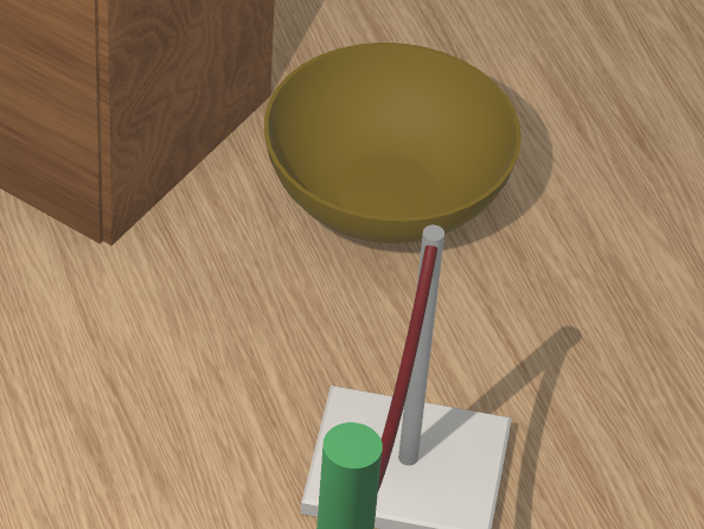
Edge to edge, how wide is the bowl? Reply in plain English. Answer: Edge to edge, the bowl spans 0.18 m.
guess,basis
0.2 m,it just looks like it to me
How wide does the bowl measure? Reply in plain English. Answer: The physical width of the bowl comes out to 0.18 m.
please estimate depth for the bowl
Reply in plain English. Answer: The camera depth at the bowl is 1.85 m.
